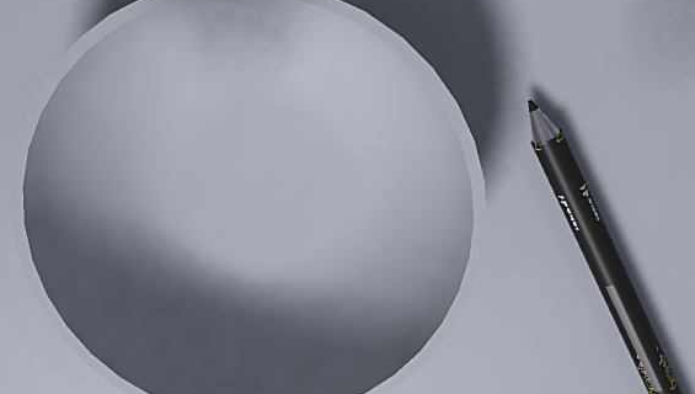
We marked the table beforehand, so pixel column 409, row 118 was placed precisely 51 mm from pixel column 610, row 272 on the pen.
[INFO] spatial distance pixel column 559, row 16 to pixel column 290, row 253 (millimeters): 69
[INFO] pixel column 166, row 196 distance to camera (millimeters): 168
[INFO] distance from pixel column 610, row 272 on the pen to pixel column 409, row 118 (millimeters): 51
